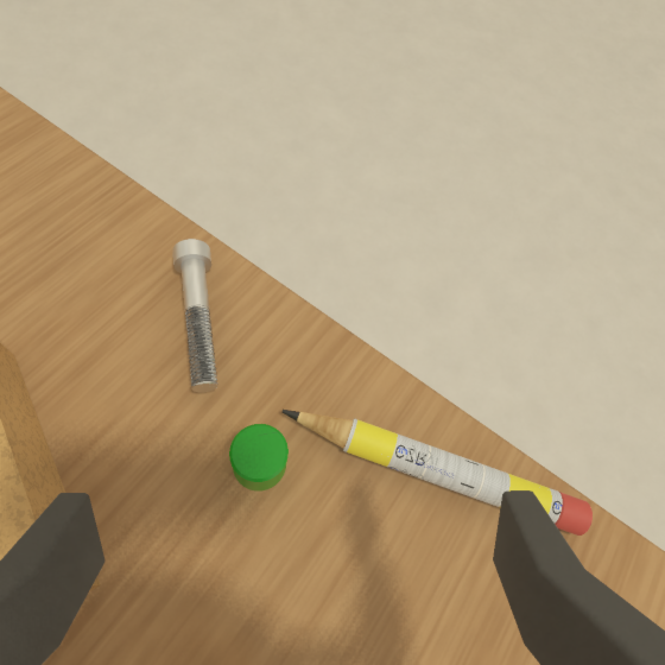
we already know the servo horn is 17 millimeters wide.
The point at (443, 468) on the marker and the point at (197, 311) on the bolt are 132 millimeters apart.
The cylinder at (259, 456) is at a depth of 197 millimeters.
